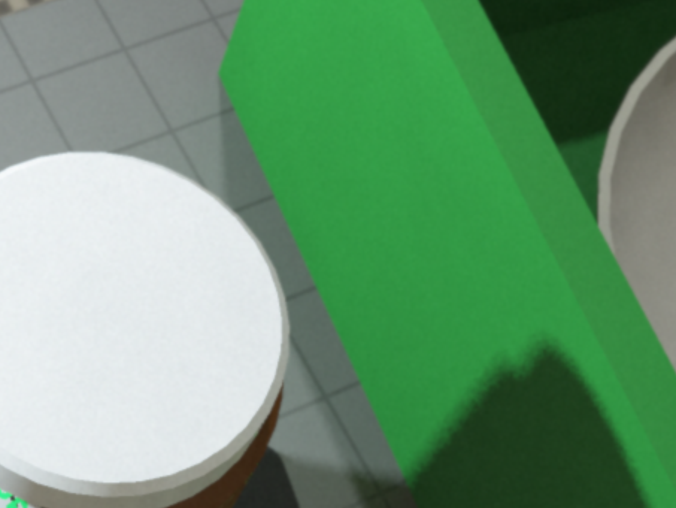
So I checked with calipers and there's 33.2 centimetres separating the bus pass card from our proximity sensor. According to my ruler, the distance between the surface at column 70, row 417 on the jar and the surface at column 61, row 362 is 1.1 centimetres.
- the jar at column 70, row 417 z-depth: 32.3 centimetres.
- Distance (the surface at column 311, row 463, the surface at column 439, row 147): 10.4 centimetres.
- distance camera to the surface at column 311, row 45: 47.3 centimetres.
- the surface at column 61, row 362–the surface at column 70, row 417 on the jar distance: 1.1 centimetres.
